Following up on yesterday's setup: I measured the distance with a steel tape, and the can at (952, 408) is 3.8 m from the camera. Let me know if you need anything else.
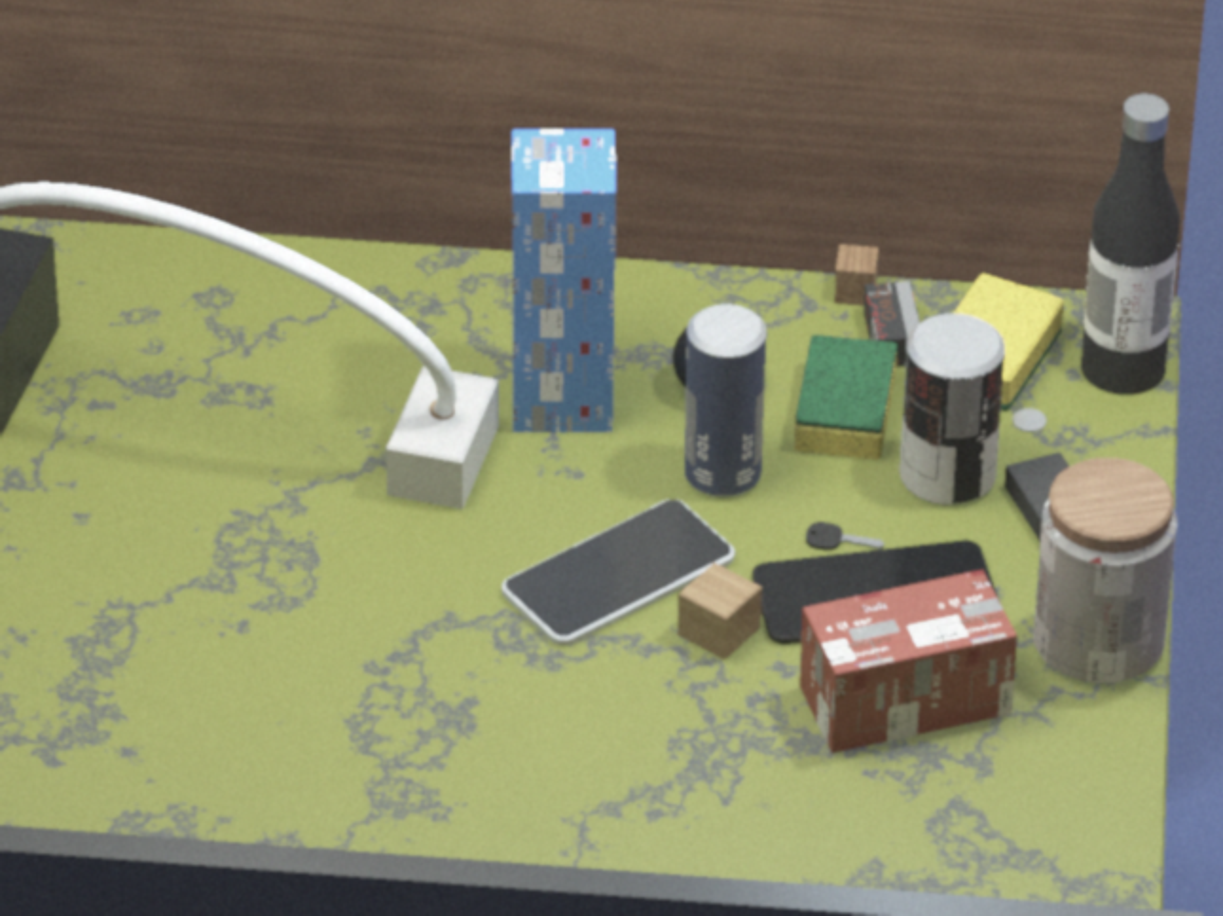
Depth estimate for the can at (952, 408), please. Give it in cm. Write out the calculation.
Depth = 380.0 cm (given)
So the depth is 380.0 cm.
